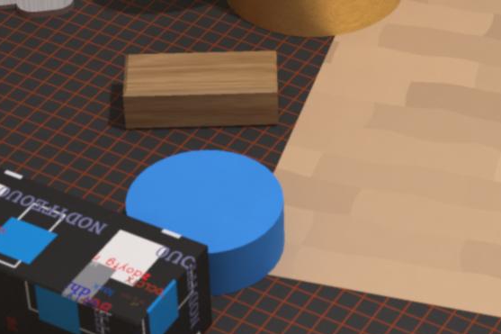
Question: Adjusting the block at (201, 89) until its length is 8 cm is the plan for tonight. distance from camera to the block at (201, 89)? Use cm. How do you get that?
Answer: Physical size ≈ 6.0 cm
Endpoints: (123, 91), (276, 87)
Size in pixels = √((276 - 123)² + (91 - 87)²) = 153 px
Focal length ≈ 1940 px
Depth = focal length × physical size / size in pixels = 1940 × 6.0 / 153 = 76.1 cm
